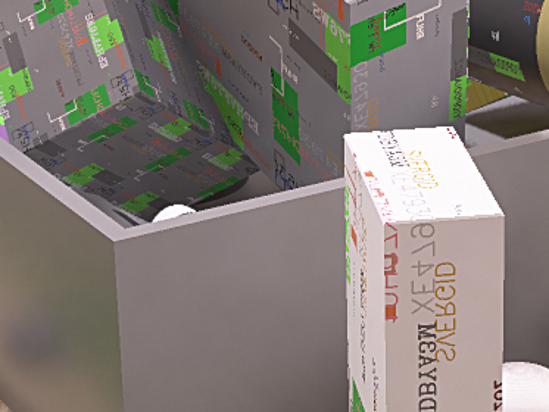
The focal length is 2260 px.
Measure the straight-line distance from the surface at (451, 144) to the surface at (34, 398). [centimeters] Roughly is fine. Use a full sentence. Measured point to point, the surface at (451, 144) and the surface at (34, 398) are 24 centimeters apart.
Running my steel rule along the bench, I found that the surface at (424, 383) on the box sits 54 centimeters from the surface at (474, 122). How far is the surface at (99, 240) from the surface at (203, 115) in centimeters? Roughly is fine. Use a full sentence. Going straight from the surface at (99, 240) to the surface at (203, 115) covers 21 centimeters.
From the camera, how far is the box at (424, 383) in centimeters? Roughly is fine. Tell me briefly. The box at (424, 383) sits 76 centimeters from the camera.
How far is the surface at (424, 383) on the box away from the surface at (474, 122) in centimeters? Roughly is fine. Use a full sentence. The Euclidean distance from the surface at (424, 383) on the box to the surface at (474, 122) measures 54 centimeters.
